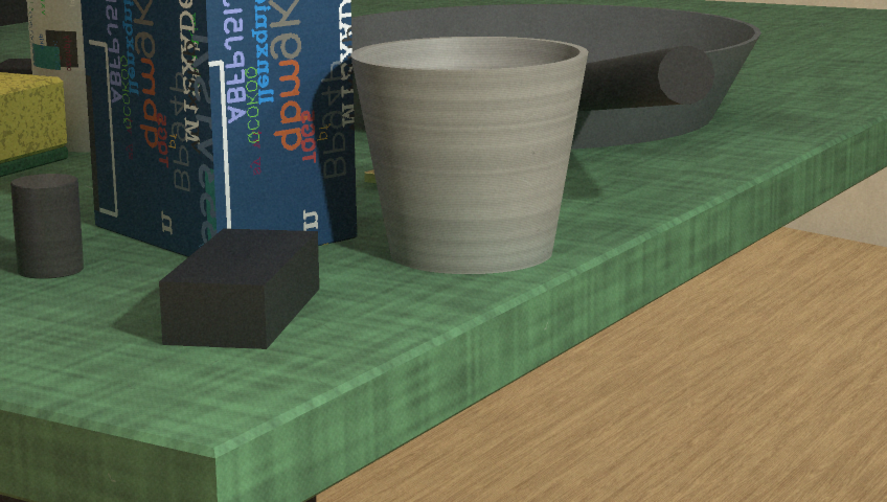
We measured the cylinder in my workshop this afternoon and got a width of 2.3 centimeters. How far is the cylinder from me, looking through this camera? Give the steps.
Actual size = 2.3 cm (from the question)
Opposite edges: (13, 228), (79, 223)
Size in pixels = √((79 - 13)² + (228 - 223)²) = 66 px
Focal length ≈ 1780 px
Depth = focal length · actual size / size in pixels = 1780 · 2.3 / 66 = 62.0 cm
